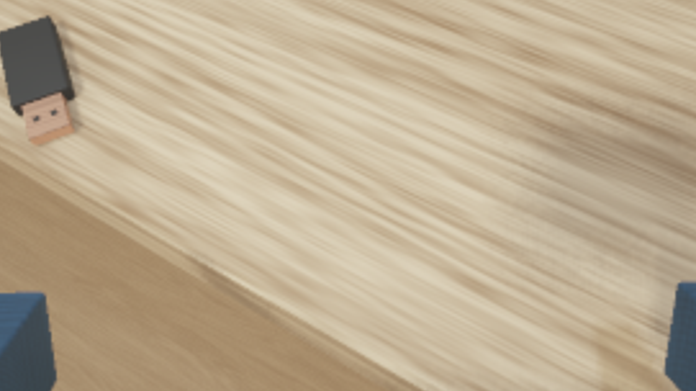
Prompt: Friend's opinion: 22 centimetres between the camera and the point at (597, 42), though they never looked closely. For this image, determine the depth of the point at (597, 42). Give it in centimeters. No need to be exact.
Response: 20

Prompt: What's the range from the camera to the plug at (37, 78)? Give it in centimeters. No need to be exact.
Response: 19

